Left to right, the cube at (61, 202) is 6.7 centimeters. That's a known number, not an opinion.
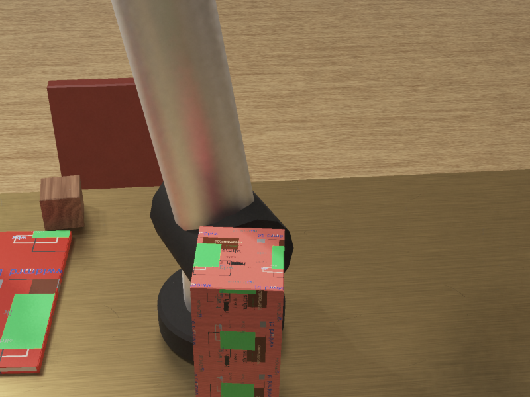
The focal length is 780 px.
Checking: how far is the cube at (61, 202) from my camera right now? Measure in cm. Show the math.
Real size ≈ 6.7 cm, as given
Edges: (40, 204), (83, 200)
Size in the image = √((83 - 40)² + (204 - 200)²) = 43 px
Depth = focal length × real size / size in the image = 780 × 6.7 / 43 = 121.5 cm
